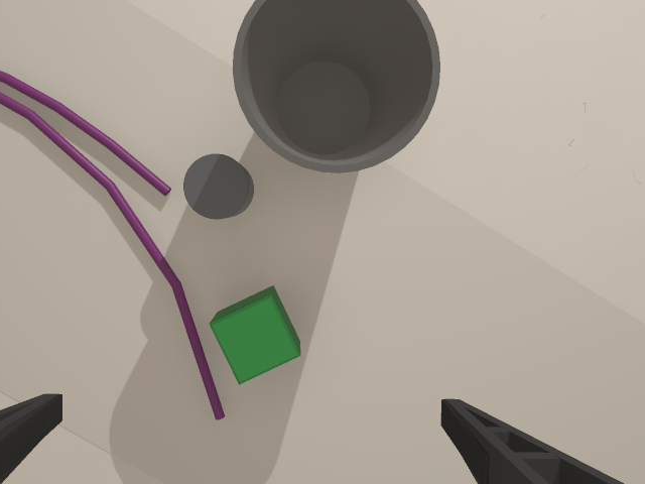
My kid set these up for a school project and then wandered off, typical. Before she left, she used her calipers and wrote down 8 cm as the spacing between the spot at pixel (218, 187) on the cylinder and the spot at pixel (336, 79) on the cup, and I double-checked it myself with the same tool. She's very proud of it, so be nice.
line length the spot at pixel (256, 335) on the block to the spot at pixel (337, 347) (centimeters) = 5
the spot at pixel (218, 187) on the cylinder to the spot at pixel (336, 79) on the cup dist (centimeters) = 8
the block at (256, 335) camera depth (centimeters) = 24
